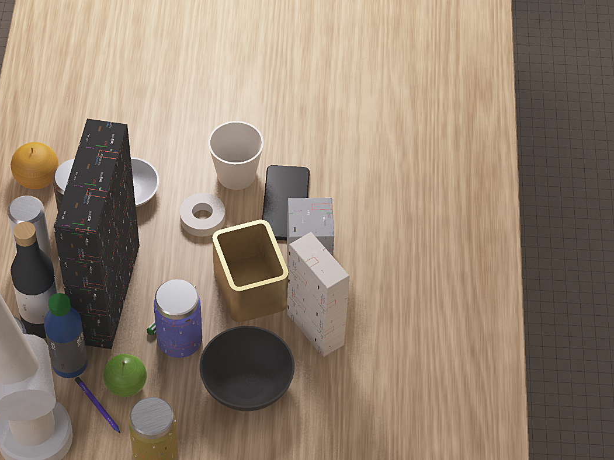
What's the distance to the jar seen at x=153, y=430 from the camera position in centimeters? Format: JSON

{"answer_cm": 220}

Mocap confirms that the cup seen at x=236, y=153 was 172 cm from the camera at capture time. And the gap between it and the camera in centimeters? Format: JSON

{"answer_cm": 172}

